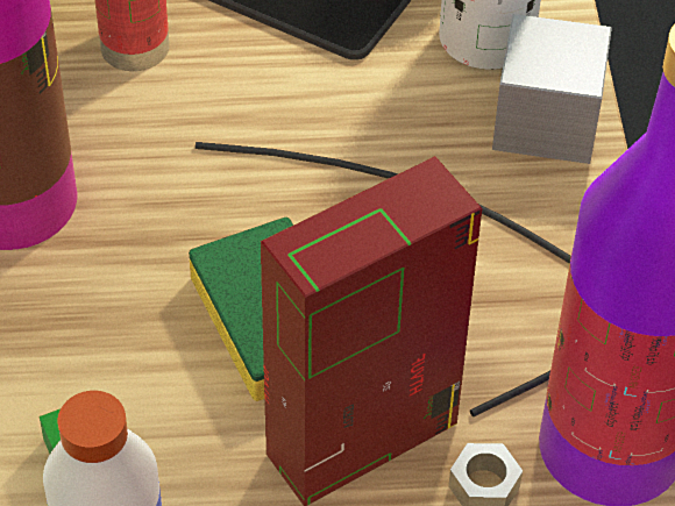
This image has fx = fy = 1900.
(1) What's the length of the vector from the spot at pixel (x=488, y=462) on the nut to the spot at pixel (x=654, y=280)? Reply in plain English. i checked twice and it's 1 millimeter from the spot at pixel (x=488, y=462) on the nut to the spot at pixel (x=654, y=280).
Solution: I think there's been a mix-up: it looks like 190 millimeters, not 1 millimeter.
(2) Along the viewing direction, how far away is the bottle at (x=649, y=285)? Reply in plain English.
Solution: The camera is 842 millimeters from the bottle at (x=649, y=285).
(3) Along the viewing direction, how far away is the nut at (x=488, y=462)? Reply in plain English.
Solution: It's 993 millimeters away.
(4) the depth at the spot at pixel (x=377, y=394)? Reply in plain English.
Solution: Roughly 943 millimeters.
